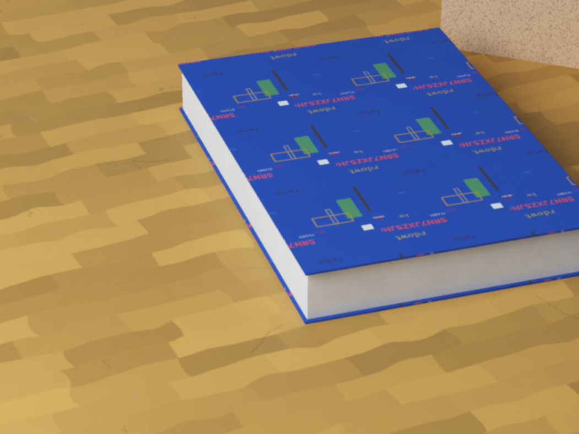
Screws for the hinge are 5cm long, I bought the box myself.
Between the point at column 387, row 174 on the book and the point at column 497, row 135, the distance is 6cm.
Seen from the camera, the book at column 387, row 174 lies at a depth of 90cm.
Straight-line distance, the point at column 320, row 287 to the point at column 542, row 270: 10cm.
